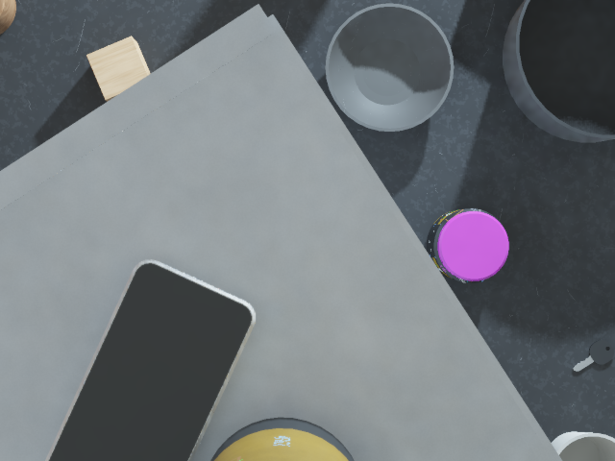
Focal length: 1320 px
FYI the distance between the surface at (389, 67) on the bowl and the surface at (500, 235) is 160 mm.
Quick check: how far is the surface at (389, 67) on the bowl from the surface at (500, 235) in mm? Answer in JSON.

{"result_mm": 160}

